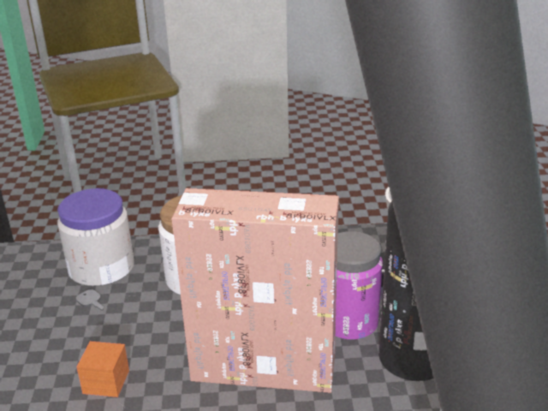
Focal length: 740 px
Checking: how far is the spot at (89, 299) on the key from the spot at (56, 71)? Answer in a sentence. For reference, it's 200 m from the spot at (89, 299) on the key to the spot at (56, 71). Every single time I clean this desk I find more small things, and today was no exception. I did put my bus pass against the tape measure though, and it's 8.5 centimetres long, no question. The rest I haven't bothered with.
It looks closer to 203.1 centimetres, so I'd double-check that 200 m.

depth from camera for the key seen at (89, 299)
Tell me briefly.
89.9 centimetres, roughly.

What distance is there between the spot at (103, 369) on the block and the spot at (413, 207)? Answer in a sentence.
They're about 49.2 centimetres apart.

